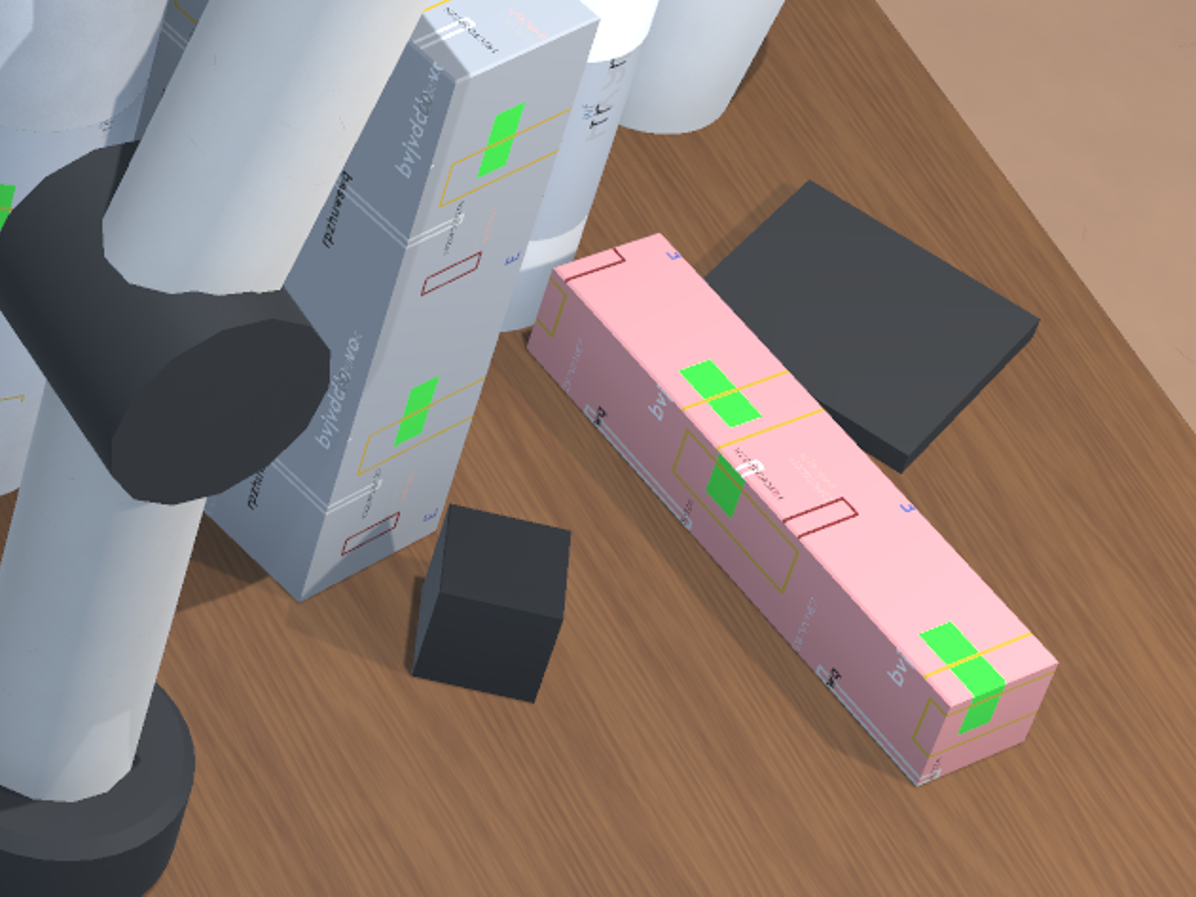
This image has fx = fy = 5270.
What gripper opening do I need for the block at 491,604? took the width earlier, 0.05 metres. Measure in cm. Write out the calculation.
Real size = 5.0 cm, as given
No estimate is needed, so the answer is 5.0 cm.
